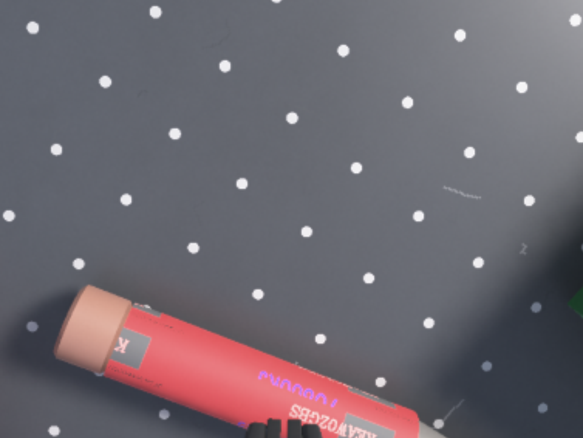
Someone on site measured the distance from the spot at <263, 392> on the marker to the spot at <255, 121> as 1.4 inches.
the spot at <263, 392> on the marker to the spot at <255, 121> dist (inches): 1.4
